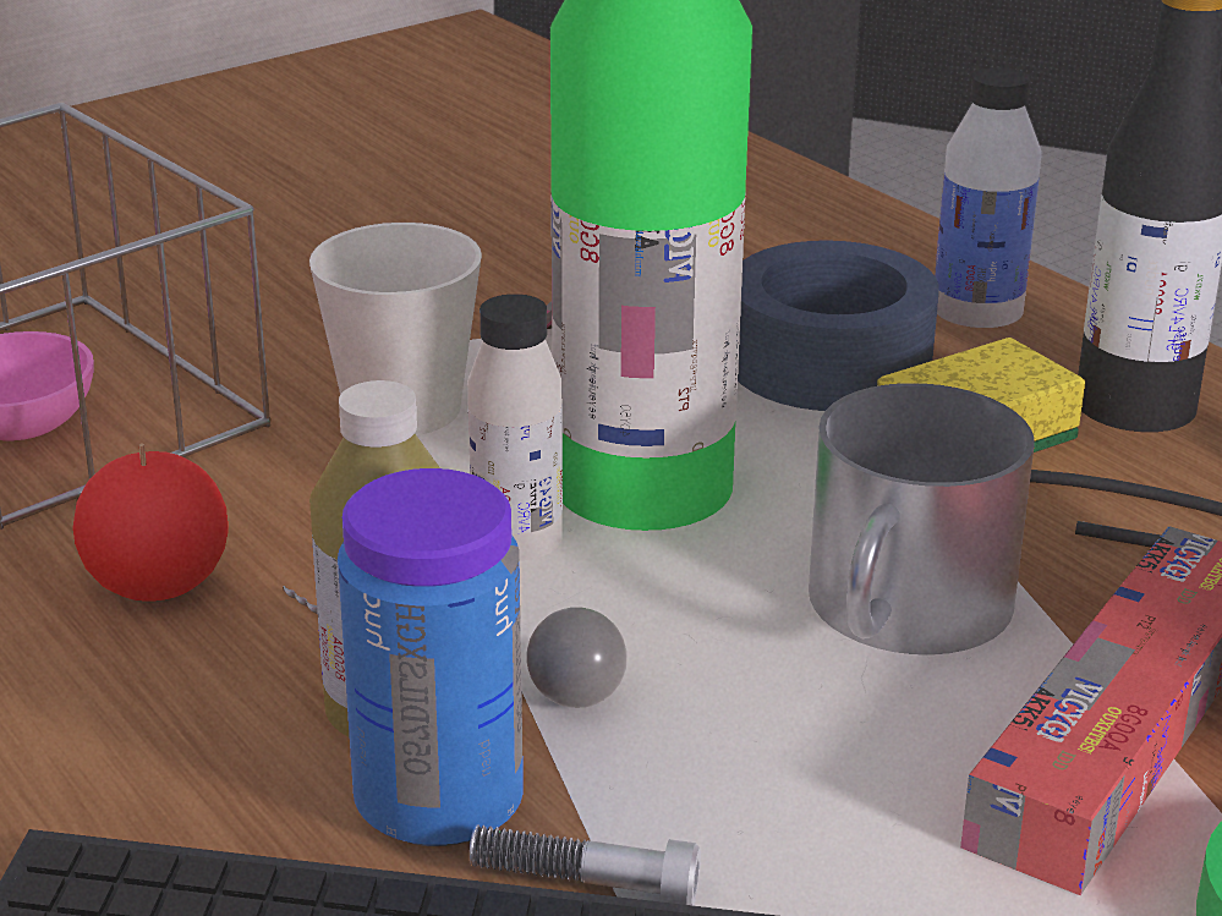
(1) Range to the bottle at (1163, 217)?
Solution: ~39.6 inches
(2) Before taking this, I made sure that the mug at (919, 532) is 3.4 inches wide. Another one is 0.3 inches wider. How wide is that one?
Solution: 3.7 inches
